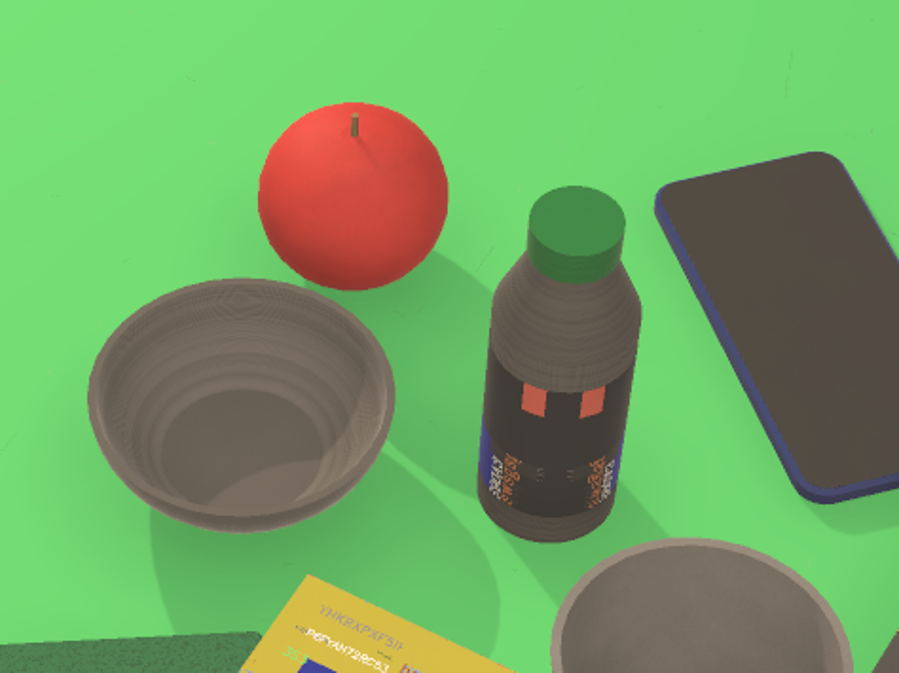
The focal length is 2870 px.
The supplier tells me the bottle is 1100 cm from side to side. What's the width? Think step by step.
1100 cm can't be right, so I'll go by the picture.
Distance from the camera ≈ 93.3 cm
Edge pixels: (488, 354), (631, 373)
Size in pixels = sqrt((631 - 488)^2 + (373 - 354)^2) = 144 px
Actual size = distance from the camera * size in pixels / focal length = 93.3 * 144 / 2870 = 4.7 cm
